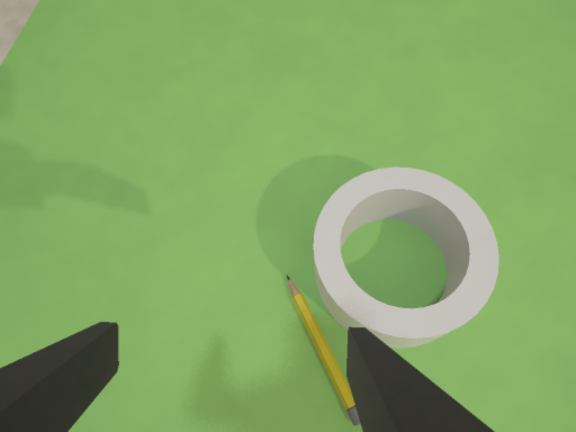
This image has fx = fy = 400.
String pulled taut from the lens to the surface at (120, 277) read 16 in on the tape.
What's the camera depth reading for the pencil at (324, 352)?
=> 13.8 in
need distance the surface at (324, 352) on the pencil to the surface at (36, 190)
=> 14.5 in
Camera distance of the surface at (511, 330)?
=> 14.1 in
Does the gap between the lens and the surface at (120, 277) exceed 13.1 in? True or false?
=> True
